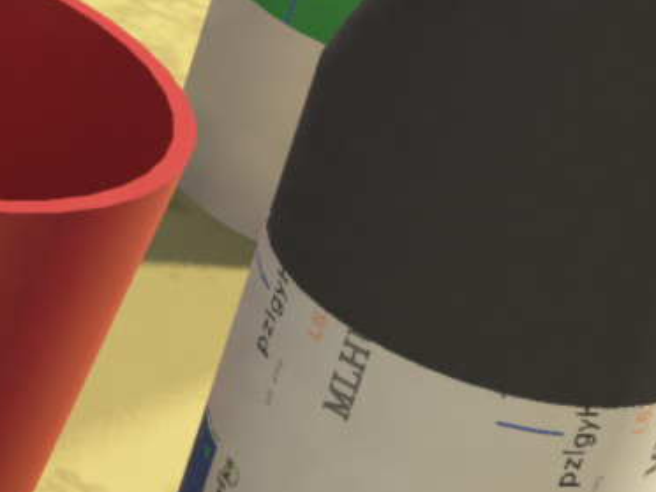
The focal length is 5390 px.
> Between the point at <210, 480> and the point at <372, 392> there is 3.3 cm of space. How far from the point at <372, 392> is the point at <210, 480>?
3.3 cm
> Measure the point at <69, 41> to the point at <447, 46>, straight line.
~10.6 cm
